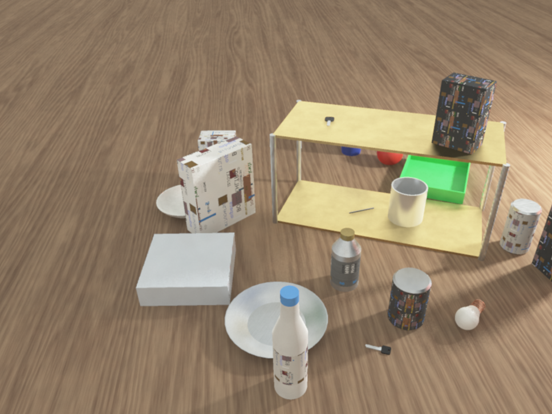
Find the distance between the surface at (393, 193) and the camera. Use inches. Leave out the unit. 49.6
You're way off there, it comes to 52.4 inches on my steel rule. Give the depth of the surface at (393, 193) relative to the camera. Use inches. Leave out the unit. 52.4
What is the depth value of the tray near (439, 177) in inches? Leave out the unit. 62.2
